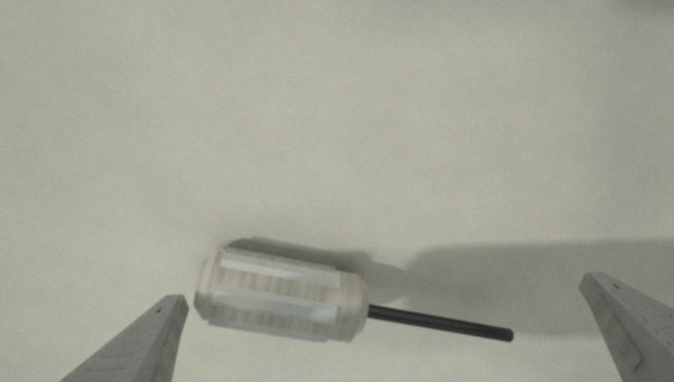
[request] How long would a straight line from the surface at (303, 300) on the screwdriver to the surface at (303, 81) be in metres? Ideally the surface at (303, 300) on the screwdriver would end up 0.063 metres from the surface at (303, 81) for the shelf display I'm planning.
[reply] 0.059
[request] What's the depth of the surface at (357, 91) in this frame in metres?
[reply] 0.096
